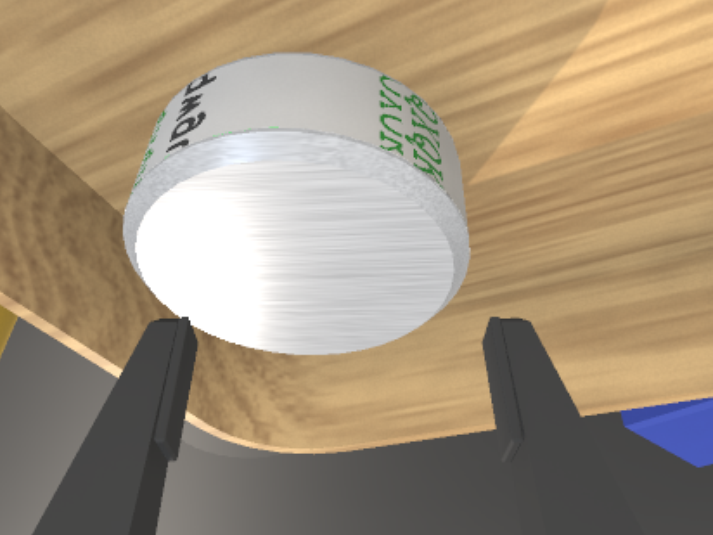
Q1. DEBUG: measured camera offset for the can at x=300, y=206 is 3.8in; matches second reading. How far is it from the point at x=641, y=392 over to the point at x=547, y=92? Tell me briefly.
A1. 2.6in

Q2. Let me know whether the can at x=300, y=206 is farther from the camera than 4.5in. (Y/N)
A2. N

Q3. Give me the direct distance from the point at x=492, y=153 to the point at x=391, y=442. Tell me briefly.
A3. I get 3in.

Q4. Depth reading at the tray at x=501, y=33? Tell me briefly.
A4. 4in.

